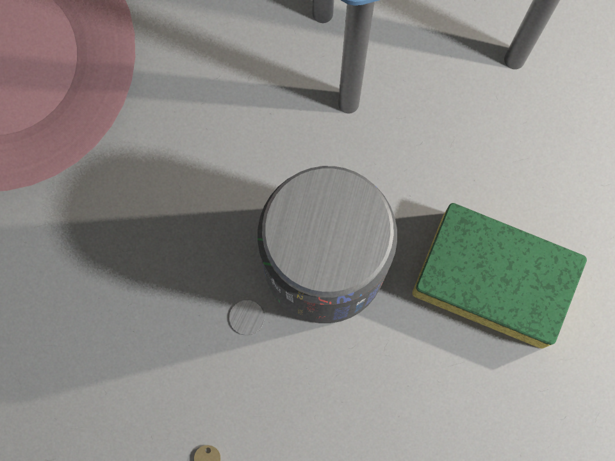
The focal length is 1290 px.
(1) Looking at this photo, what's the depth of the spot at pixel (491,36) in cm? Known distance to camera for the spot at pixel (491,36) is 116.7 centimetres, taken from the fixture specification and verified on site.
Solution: 116.7 centimetres
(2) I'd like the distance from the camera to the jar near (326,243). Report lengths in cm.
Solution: 95.3 centimetres
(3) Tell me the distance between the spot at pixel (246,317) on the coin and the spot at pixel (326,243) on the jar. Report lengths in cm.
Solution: 19.4 centimetres
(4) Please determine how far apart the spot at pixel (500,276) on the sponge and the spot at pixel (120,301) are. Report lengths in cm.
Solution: 32.7 centimetres
